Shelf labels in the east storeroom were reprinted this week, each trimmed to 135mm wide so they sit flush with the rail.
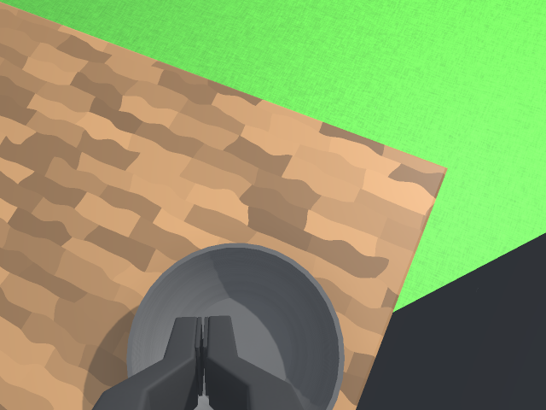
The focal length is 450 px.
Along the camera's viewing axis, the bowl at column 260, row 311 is 296mm out.
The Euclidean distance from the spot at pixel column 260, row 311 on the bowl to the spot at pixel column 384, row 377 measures 509mm.
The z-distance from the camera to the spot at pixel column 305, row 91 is 1368mm.
